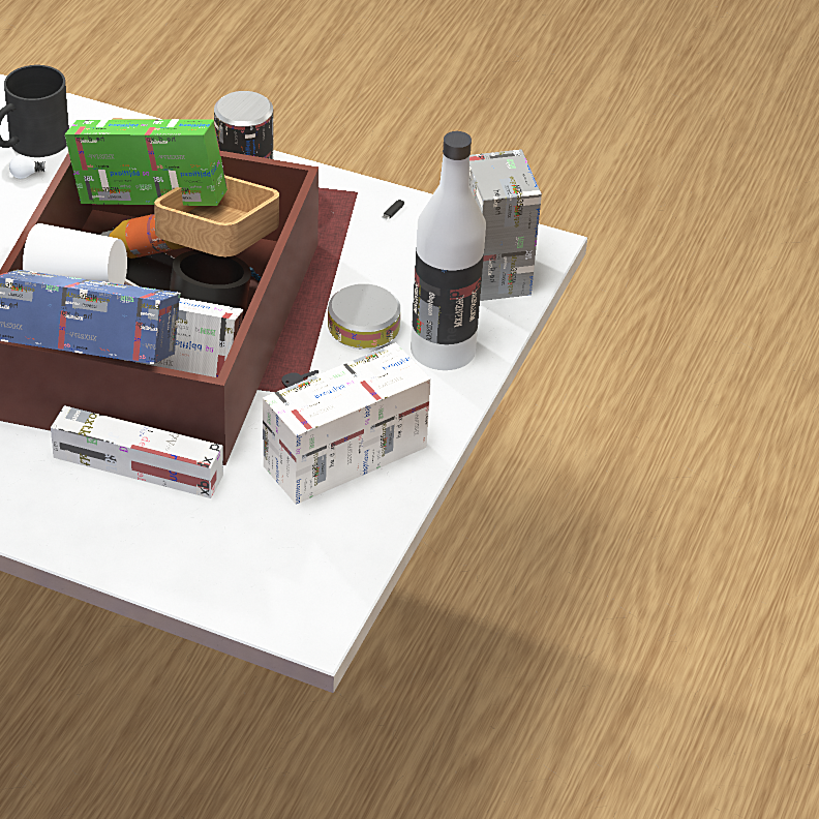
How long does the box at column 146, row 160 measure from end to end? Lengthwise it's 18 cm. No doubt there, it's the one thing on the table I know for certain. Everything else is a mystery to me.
18 cm
